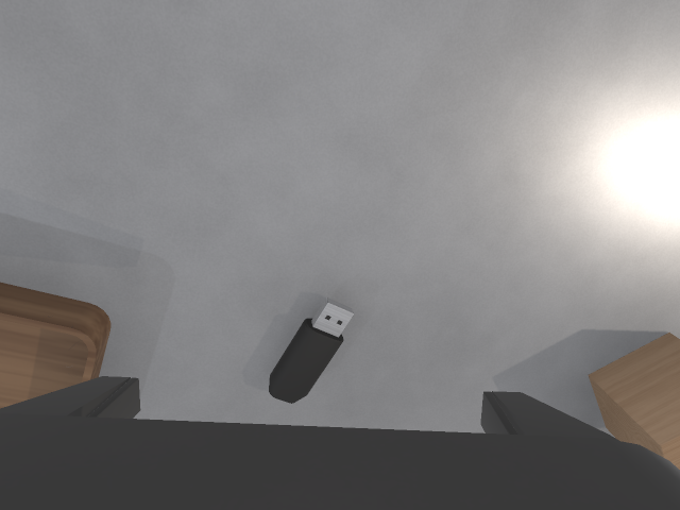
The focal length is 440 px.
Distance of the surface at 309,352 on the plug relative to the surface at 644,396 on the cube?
15.1 centimeters
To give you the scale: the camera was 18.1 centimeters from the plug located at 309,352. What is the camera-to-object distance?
18.1 centimeters
